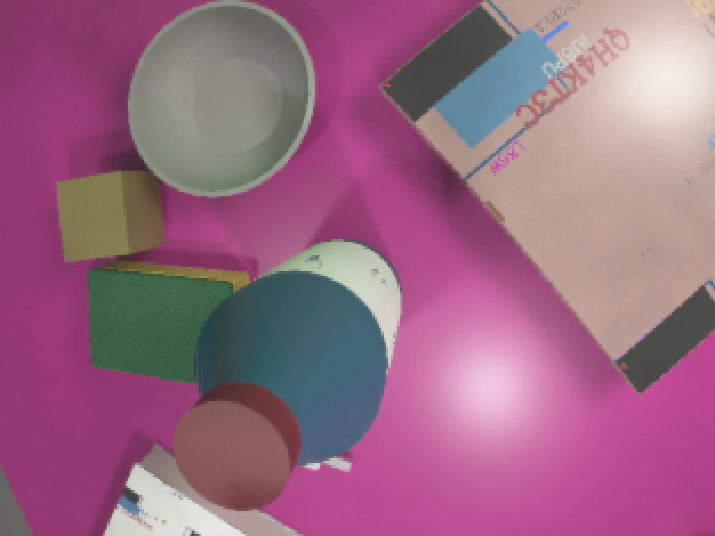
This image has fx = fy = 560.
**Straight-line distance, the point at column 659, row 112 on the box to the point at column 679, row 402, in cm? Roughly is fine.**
18 cm.

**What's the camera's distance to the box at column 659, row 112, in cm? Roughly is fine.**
25 cm.

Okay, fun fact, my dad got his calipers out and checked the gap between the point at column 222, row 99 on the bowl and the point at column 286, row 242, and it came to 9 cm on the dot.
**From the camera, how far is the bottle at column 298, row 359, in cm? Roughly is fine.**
16 cm.

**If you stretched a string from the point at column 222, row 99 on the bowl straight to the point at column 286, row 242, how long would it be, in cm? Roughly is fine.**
9 cm.

